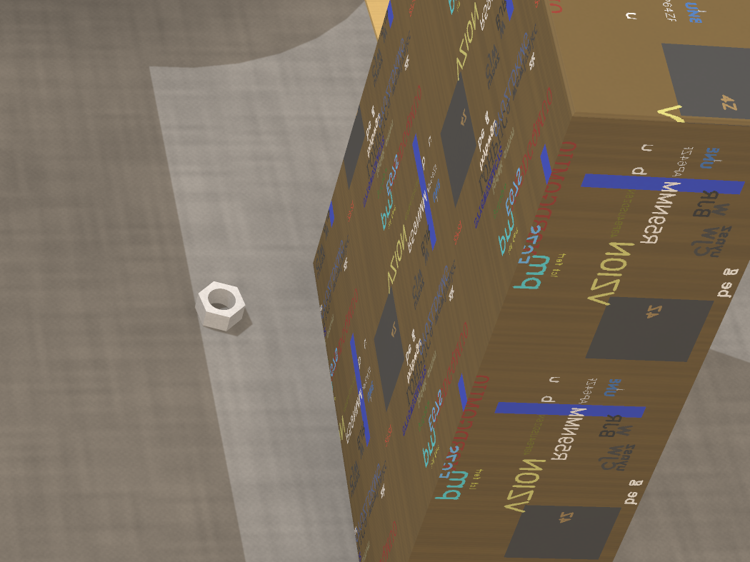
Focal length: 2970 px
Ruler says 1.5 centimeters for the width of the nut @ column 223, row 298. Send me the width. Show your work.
Actual span = 1.5 cm, as given
No estimate is needed, so the answer is 1.5 cm.
